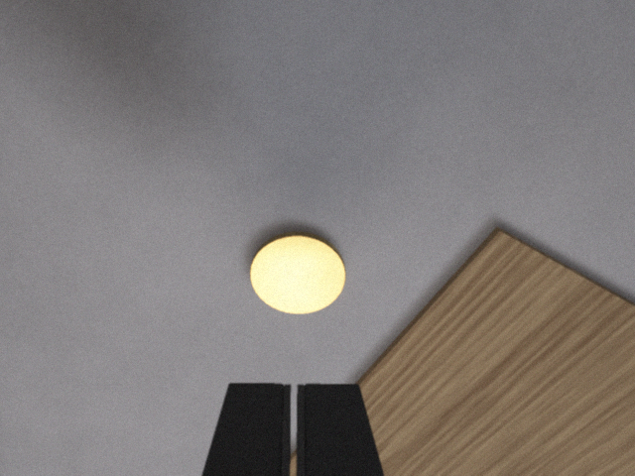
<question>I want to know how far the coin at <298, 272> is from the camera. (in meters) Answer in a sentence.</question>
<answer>The camera is separated from the coin at <298, 272> by 0.113 m.</answer>
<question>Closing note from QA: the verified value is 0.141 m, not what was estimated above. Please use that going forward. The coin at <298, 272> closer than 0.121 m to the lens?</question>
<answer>No</answer>
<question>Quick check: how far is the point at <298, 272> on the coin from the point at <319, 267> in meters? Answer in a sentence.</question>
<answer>In the real scene, the point at <298, 272> on the coin and the point at <319, 267> are separated by 0.006 m, point to point.</answer>
